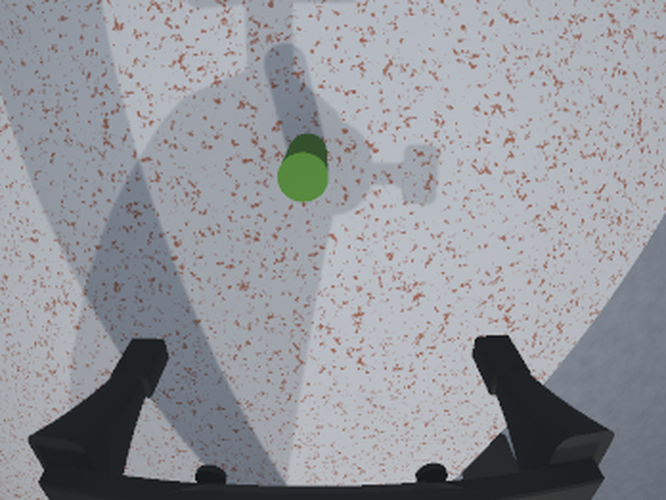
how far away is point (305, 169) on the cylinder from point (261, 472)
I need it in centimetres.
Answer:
About 28.3 centimeters.
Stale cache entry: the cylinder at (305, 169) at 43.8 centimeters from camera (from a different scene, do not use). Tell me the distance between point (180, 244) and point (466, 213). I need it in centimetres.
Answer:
About 17.6 centimeters.
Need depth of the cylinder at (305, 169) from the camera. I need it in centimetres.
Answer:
About 18.3 centimeters.
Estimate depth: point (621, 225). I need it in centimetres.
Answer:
About 26.2 centimeters.
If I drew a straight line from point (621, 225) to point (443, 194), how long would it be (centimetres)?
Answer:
About 13.7 centimeters.
